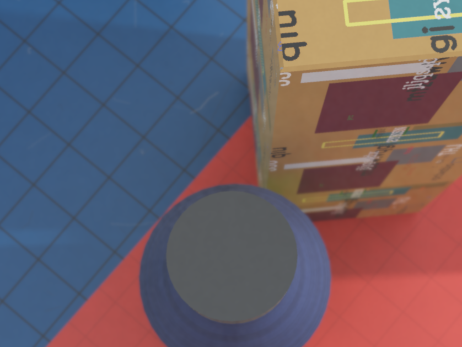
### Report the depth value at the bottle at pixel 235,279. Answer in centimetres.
17.7

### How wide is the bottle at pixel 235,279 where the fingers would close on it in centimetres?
5.4

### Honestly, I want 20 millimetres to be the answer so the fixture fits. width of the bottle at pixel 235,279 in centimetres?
5.4

